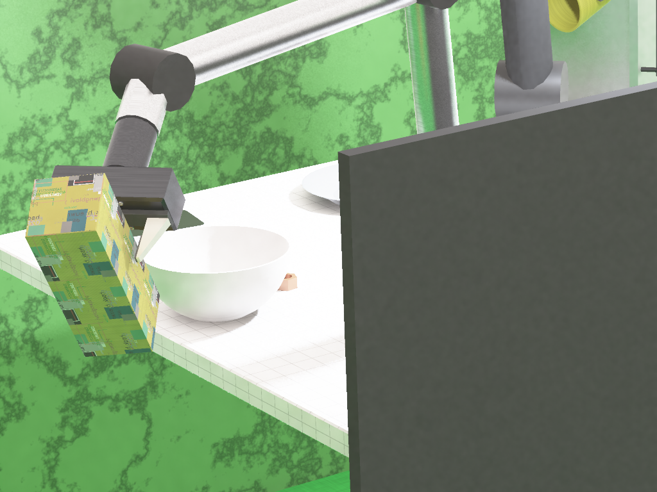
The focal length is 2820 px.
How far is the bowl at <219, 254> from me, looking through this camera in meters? Approximately 3.32 m.
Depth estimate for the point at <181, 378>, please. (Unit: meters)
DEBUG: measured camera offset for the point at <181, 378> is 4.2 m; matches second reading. Using the given value, 4.2 m.
